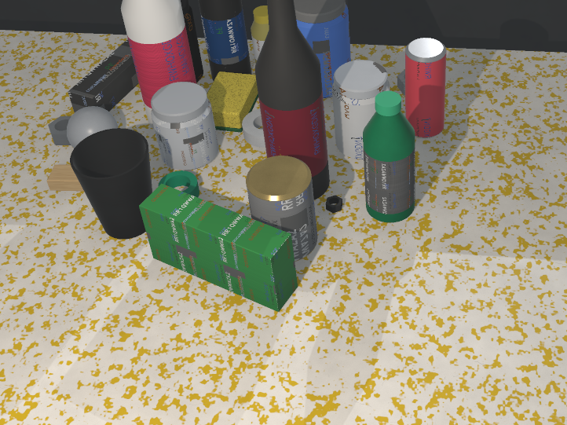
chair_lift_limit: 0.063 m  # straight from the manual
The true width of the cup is 0.079 m.
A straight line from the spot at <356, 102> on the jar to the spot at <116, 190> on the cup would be 0.307 m long.
